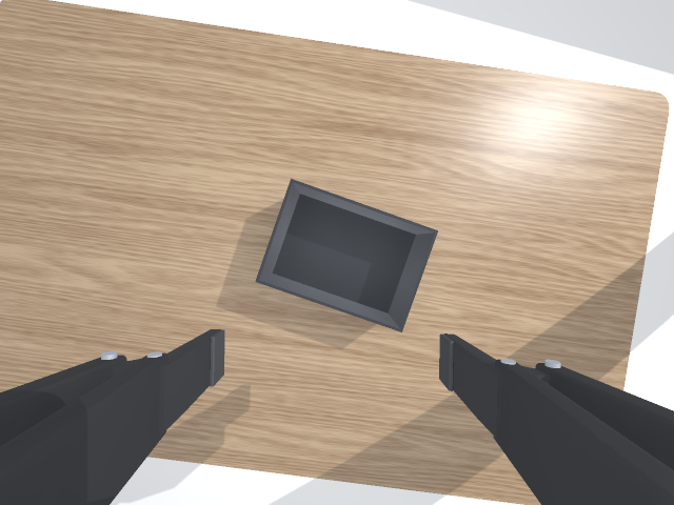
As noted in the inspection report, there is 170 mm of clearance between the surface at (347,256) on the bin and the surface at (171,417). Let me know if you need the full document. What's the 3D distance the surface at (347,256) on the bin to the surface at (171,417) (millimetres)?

170 mm

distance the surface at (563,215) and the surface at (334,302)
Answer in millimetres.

About 184 mm

